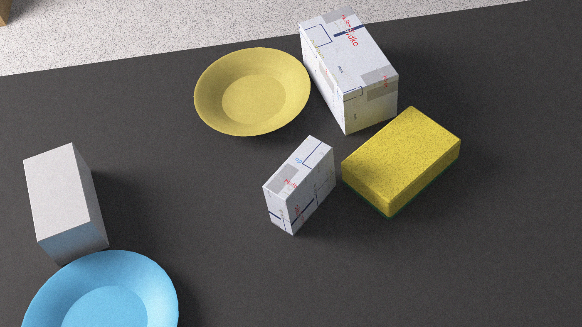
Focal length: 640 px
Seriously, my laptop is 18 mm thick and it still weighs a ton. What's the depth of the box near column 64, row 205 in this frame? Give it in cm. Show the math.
True size ≈ 12.7 cm
Opposite edges: (49, 150), (77, 259)
Size in pixels = √((77 - 49)² + (259 - 150)²) = 113 px
Depth = focal length · true size / size in pixels = 640 · 12.7 / 113 = 71.9 cm
